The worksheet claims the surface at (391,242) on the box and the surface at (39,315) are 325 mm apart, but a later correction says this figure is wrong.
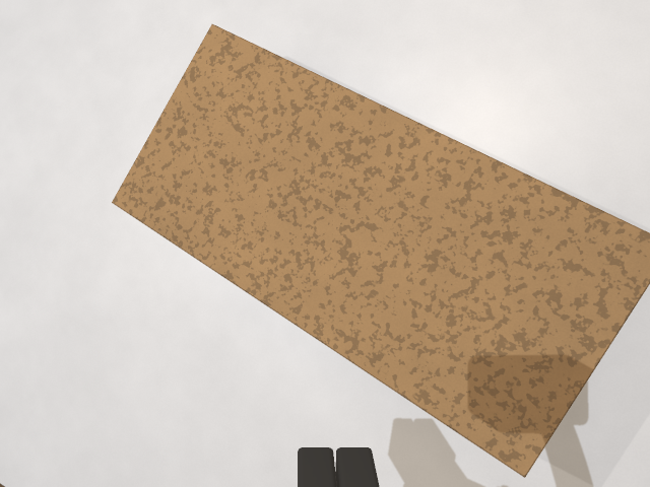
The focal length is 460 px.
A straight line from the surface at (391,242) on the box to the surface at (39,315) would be 255 mm long.
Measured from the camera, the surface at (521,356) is 201 mm away.
